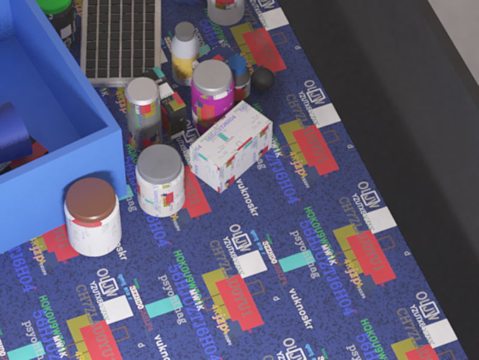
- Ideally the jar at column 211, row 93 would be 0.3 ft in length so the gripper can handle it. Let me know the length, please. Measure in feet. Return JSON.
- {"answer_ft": 0.4}
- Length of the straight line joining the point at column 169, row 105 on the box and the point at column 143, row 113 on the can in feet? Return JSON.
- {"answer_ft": 0.2}
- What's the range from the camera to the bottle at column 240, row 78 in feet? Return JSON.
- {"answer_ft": 9.3}
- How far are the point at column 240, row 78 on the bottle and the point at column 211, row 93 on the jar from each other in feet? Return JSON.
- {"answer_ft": 0.3}
